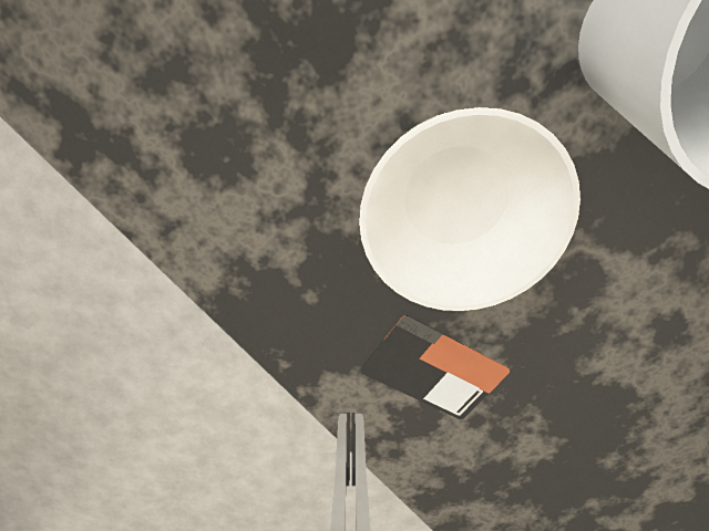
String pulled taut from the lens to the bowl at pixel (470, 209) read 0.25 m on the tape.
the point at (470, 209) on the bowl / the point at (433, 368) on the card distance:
0.11 m.
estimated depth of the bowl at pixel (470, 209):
0.25 m.
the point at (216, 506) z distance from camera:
1.46 m.
